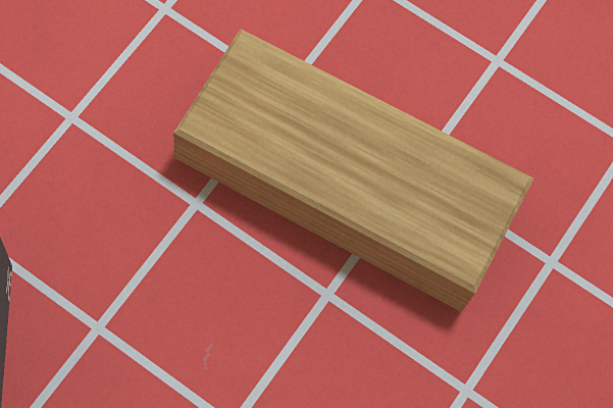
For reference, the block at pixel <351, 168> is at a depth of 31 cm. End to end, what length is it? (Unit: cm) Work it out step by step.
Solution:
Depth = 31.0 cm (your figure)
Endpoints: (200, 91), (498, 245)
Span in pixels = √((498 − 200)² + (245 − 91)²) = 335 px
Focal length ≈ 1270 px
Actual span = depth × span in pixels ÷ focal length = 31.0 × 335 ÷ 1270 = 8.2 cm
